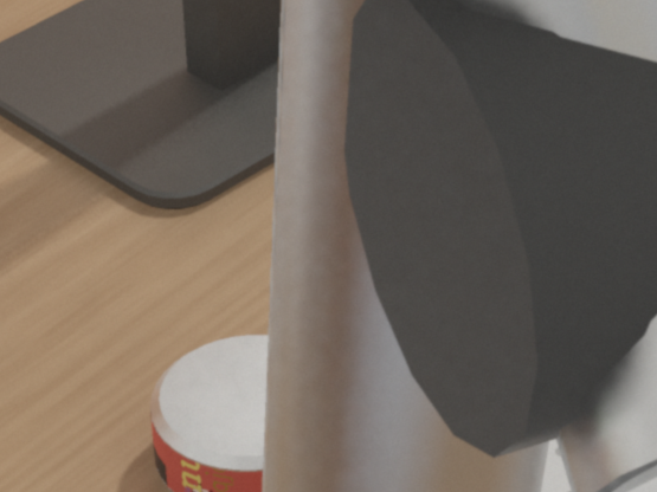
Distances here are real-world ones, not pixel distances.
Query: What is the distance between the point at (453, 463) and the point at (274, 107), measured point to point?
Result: Approx. 64.7 cm
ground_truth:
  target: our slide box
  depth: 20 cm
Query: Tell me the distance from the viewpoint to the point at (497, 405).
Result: Approx. 55.4 cm
